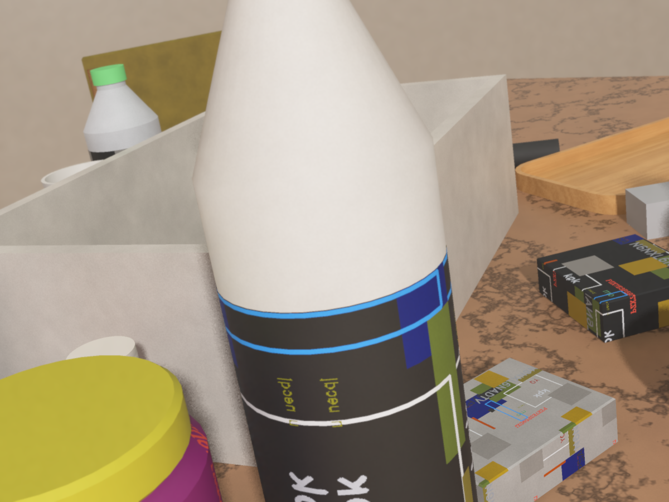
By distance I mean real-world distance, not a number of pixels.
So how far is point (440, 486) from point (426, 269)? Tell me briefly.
Just about 2.9 inches.
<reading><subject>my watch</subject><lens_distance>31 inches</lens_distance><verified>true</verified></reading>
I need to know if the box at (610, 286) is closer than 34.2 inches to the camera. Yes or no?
Yes.
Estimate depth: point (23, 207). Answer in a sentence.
I'd estimate 21.6 inches.
